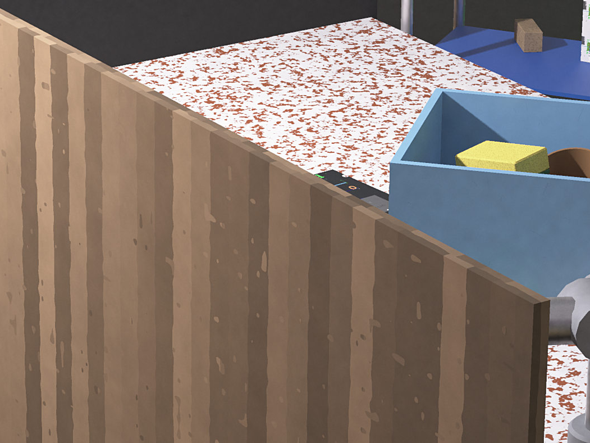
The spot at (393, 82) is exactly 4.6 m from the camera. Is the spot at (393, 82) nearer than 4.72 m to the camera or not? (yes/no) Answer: Yes.
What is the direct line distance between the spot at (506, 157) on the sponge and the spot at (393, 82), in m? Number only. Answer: 0.85
